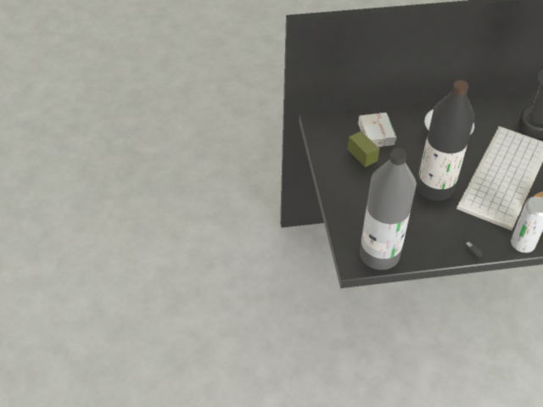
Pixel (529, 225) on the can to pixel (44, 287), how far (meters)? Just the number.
1.5
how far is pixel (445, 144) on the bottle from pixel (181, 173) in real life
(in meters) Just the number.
1.29
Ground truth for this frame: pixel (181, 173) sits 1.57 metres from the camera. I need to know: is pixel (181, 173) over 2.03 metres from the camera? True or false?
false
